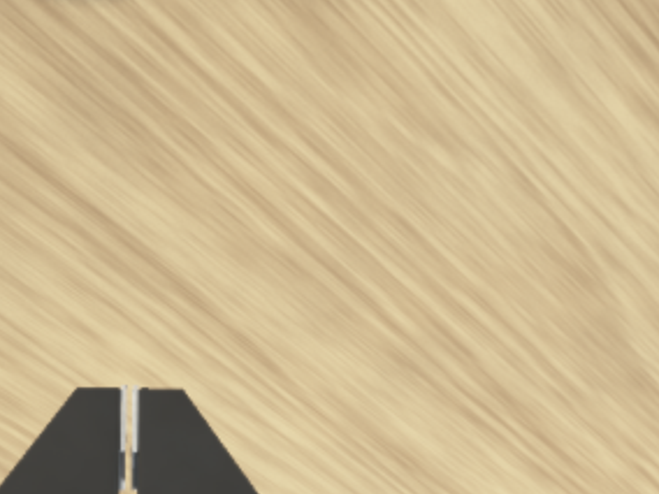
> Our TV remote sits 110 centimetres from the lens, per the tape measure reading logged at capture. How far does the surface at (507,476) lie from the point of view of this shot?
Approximately 32.6 centimetres
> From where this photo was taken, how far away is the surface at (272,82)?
Approximately 23.5 centimetres
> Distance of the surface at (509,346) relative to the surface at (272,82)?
Approximately 10.7 centimetres
